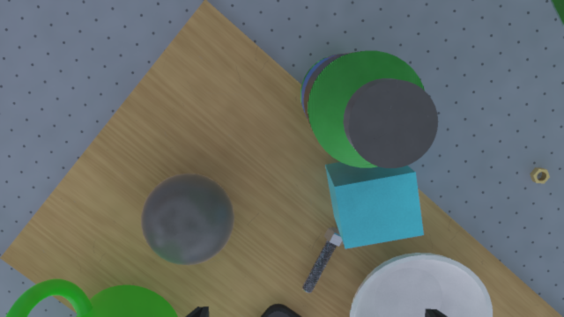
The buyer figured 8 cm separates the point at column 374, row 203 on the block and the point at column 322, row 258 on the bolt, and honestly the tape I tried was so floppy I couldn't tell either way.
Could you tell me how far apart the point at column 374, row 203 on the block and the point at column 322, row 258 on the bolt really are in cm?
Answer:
7.4 cm
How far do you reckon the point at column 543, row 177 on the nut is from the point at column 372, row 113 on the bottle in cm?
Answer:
21.4 cm
